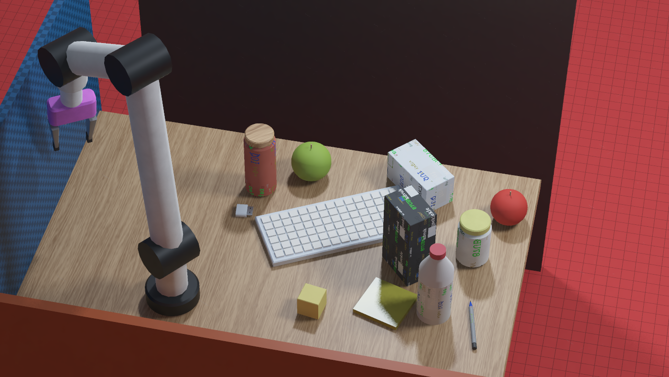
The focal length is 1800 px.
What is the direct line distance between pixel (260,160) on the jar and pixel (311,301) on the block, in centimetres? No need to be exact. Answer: 33 centimeters
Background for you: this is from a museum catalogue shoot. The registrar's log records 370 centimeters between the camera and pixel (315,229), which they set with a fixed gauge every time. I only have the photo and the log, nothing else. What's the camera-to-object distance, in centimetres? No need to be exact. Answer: 370 centimeters
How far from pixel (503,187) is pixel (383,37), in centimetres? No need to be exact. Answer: 53 centimeters
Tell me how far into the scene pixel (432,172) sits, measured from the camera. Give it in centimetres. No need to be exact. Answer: 374 centimeters
